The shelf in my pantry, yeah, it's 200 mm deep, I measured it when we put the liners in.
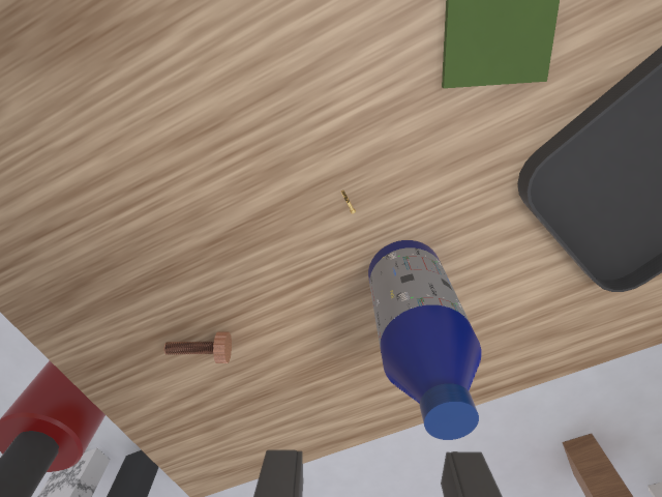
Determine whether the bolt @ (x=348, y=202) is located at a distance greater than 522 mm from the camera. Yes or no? no
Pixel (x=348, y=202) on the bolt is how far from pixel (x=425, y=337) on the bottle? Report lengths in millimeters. 132 mm
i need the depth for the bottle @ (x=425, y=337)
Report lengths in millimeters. 259 mm
